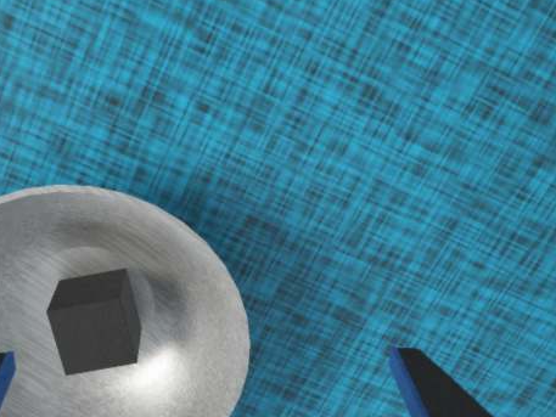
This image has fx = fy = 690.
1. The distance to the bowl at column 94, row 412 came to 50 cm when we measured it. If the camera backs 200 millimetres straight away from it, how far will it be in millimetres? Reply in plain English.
It works out to 700 millimetres.
